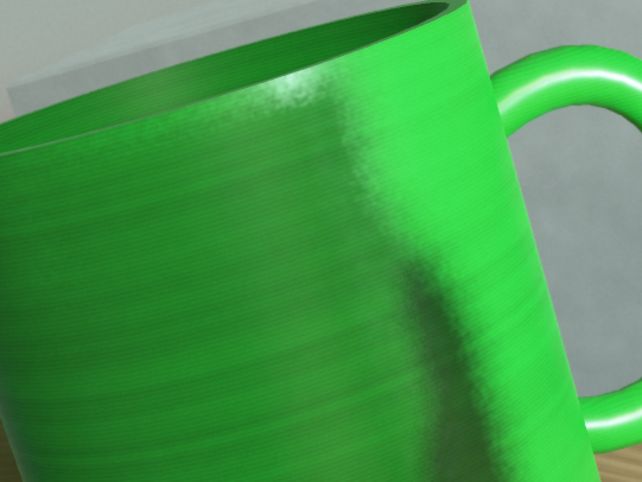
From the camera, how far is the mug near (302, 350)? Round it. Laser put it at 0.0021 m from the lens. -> I think there's been a mix-up: it looks like 0.25 m, not 0.0021 m.
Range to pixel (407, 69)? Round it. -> 0.26 m
